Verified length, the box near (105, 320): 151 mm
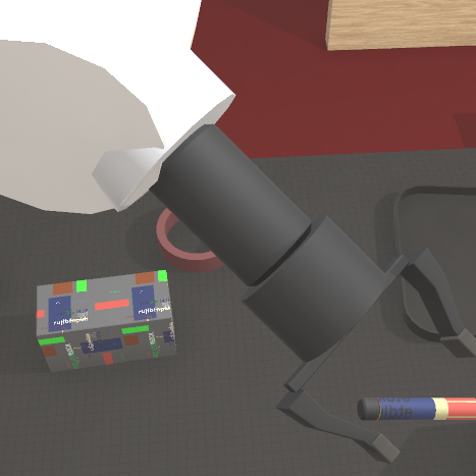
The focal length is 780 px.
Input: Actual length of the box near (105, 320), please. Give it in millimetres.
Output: 151 mm
